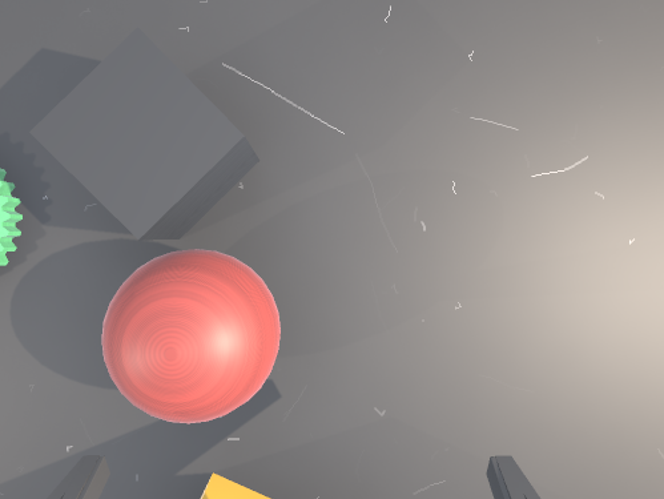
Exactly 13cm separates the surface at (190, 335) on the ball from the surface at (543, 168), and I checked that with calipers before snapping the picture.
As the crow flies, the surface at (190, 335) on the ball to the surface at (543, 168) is 13cm.
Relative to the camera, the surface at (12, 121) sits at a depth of 16cm.
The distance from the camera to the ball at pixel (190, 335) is 11cm.
